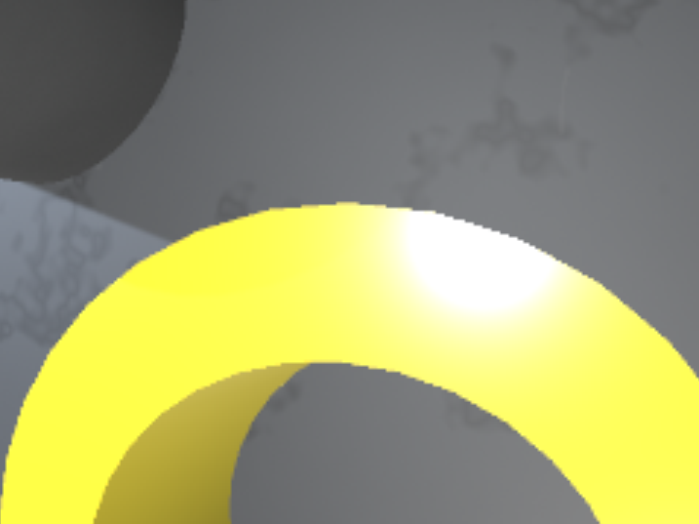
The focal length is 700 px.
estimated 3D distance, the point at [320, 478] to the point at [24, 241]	9 cm
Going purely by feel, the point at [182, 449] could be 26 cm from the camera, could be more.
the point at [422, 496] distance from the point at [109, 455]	6 cm
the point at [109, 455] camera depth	9 cm
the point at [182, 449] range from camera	11 cm
